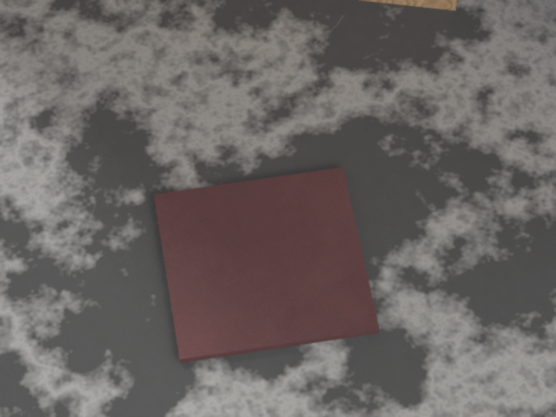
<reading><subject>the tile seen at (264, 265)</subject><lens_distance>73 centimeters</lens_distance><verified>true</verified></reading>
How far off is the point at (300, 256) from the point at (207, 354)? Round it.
In the real scene, the point at (207, 354) and the point at (300, 256) are separated by 5 centimeters, point to point.

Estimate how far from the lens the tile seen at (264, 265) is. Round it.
The camera is separated from the tile seen at (264, 265) by 73 centimeters.

